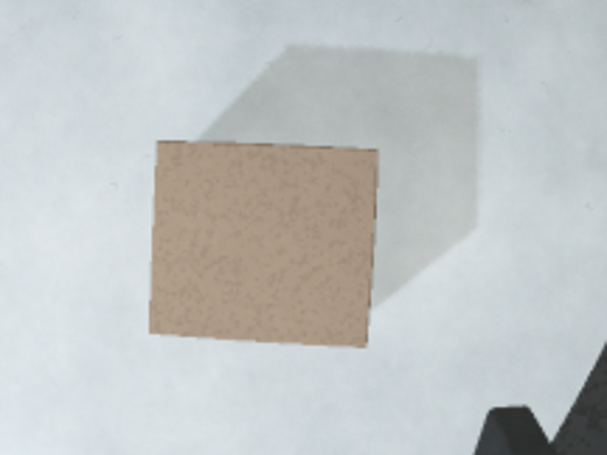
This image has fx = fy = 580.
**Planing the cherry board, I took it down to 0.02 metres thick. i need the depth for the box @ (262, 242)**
The camera sees the box @ (262, 242) at a depth of 0.184 metres.

